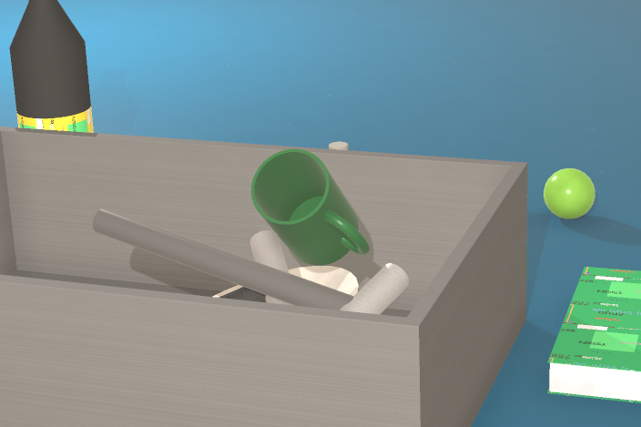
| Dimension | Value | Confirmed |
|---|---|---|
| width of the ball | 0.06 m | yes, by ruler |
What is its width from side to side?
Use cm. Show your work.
True span ≈ 6.0 cm (from the question)
So the width is 6.0 cm.
